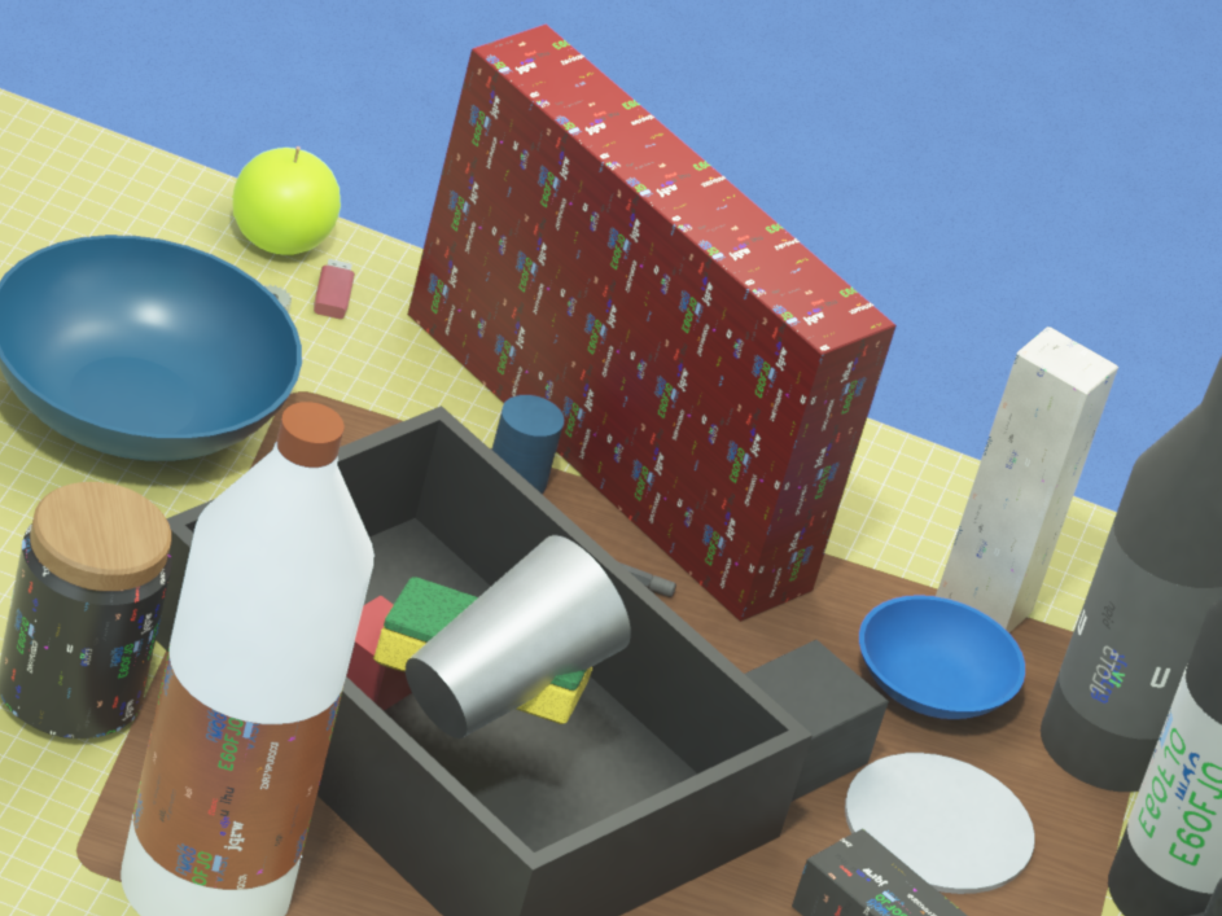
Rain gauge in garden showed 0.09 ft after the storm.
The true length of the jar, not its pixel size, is 0.4 ft.
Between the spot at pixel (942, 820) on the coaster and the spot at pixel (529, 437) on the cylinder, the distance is 1.1 ft.
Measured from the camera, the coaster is 9.8 ft away.
